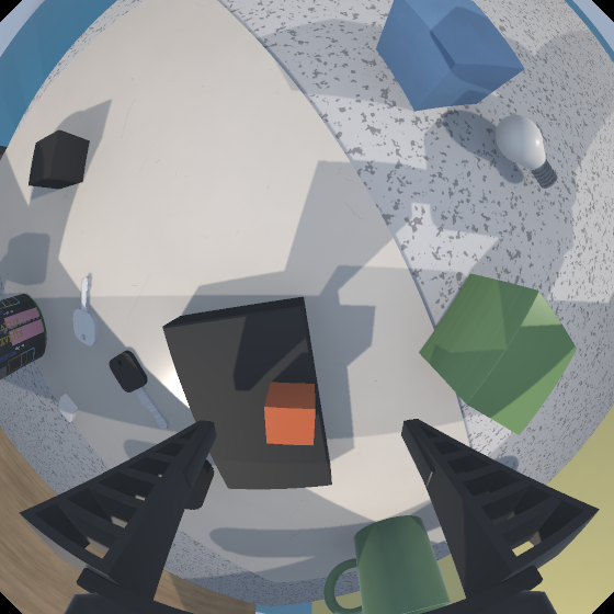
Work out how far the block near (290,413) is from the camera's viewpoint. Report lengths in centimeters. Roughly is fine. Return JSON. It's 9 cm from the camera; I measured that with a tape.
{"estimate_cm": 9}
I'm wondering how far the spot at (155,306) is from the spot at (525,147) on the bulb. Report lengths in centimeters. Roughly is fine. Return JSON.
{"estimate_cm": 21}
